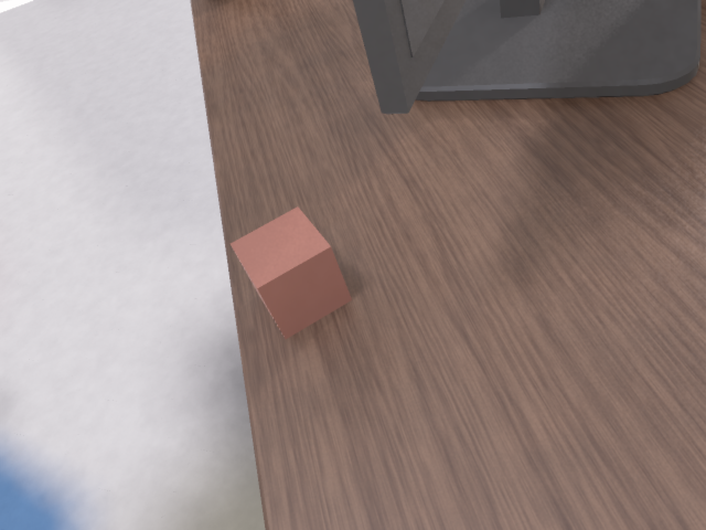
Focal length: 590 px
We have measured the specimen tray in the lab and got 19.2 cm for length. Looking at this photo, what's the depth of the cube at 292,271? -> Approx. 24.1 cm
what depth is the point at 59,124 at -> Approx. 263.8 cm
